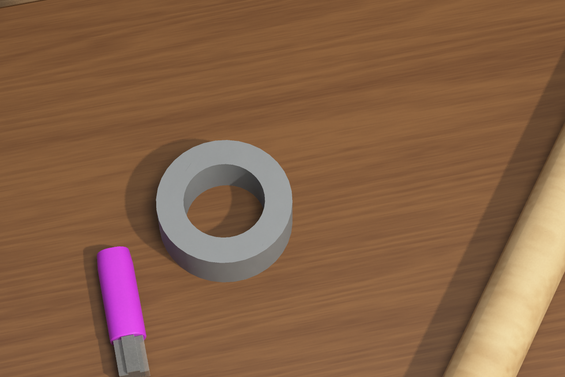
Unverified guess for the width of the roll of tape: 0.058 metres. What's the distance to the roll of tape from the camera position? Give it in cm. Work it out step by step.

True size ≈ 5.3 cm
Edge pixels: (156, 211), (292, 211)
Size in the image = 292 − 156 = 136 px
Focal length ≈ 1810 px
Depth = focal length × true size ÷ size in the image = 1810 × 5.3 ÷ 136 = 70.5 cm
